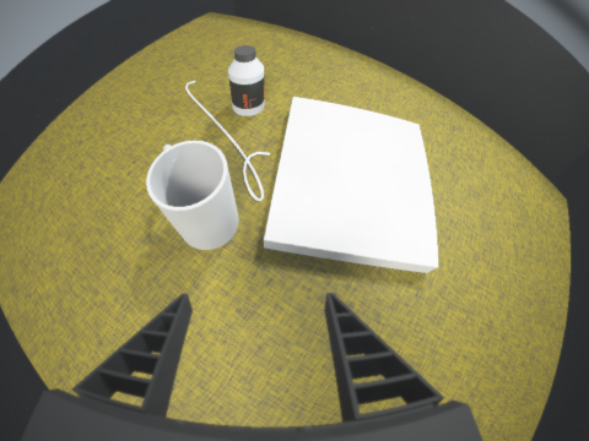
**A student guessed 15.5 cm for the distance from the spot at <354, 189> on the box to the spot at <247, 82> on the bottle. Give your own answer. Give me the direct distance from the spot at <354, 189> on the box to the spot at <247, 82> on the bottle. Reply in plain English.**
Around 20.8 cm.

